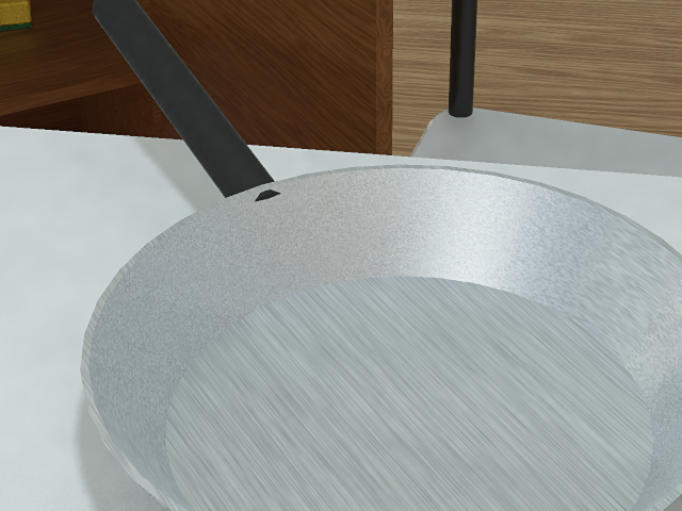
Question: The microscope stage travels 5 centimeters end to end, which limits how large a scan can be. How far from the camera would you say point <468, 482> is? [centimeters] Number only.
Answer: 51

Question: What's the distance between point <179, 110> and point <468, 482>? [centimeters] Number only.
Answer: 23

